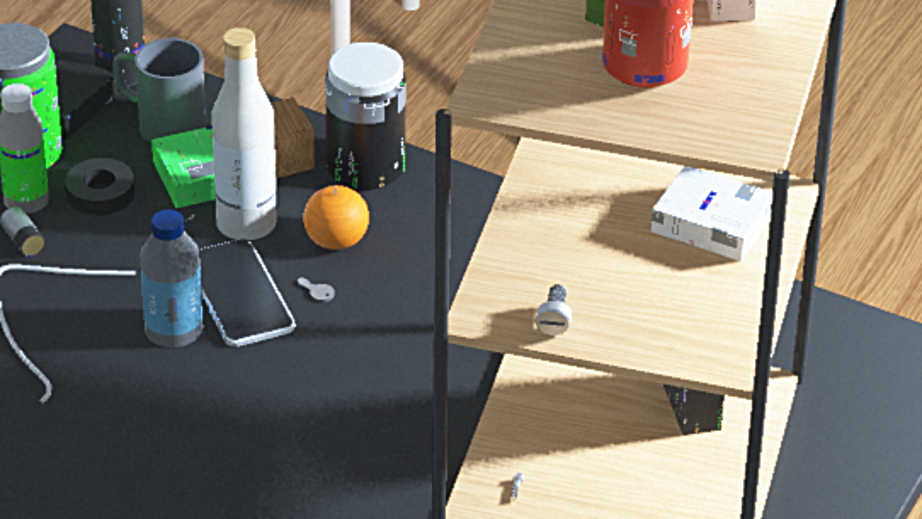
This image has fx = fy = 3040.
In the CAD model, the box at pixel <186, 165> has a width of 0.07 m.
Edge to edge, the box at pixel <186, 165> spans 0.07 m.
